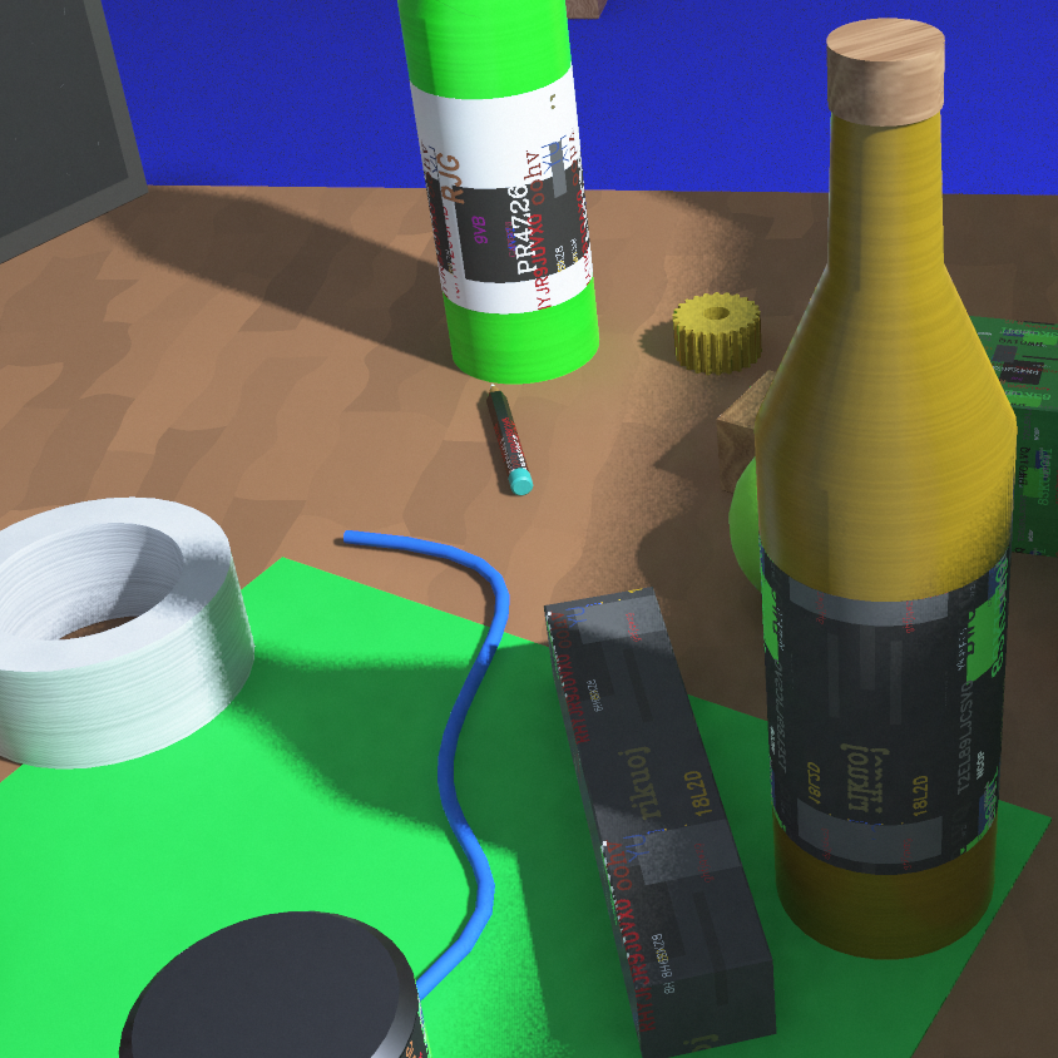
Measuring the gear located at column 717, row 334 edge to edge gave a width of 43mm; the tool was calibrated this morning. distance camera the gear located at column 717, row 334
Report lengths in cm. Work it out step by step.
True size ≈ 4.3 cm (from the question)
Edges: (675, 337), (760, 330)
Size in the image = √((760 − 675)² + (337 − 330)²) = 85 px
Focal length ≈ 1860 px
Depth = focal length × true size ÷ size in the image = 1860 × 4.3 ÷ 85 = 94.1 cm
